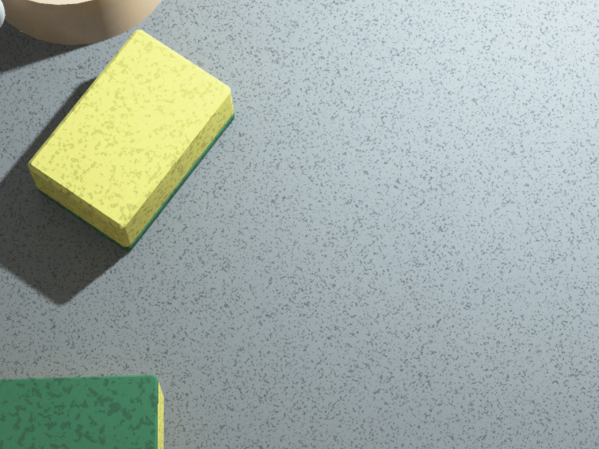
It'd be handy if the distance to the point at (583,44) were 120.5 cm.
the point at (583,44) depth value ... 113.5 cm
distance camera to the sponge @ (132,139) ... 108.8 cm
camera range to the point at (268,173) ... 111.7 cm
